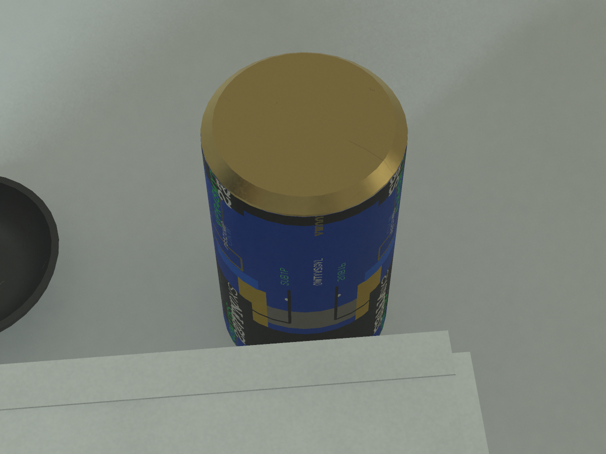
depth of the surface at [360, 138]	34.1 centimetres
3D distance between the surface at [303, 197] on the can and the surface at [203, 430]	14.1 centimetres
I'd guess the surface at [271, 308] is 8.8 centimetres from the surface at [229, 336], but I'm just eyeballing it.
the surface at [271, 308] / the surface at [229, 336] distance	6.3 centimetres
